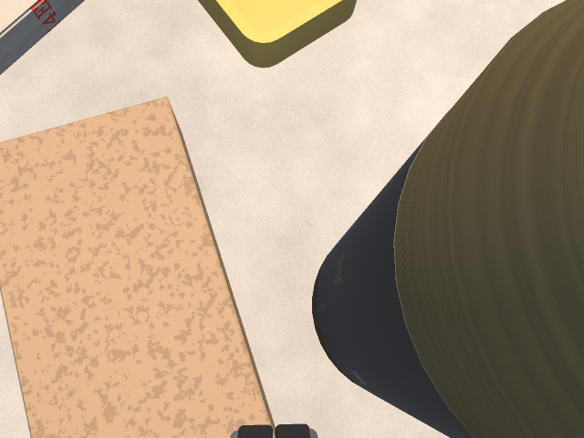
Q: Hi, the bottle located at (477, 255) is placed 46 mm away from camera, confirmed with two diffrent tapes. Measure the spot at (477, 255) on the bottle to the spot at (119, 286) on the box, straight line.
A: Approx. 127 mm
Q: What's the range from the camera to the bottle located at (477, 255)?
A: 46 mm
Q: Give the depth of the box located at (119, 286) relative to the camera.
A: Approx. 148 mm
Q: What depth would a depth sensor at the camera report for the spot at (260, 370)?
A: Approx. 176 mm
